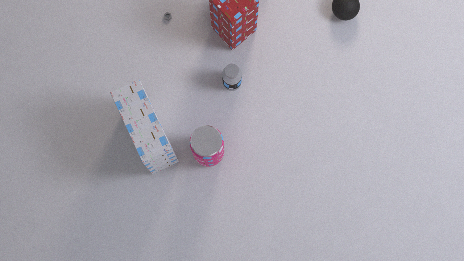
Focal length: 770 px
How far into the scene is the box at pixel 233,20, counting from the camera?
roughly 1.53 m
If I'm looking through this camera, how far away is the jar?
roughly 1.54 m
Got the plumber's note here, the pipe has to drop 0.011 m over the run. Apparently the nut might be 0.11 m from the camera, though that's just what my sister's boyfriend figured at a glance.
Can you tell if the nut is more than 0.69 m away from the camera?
yep
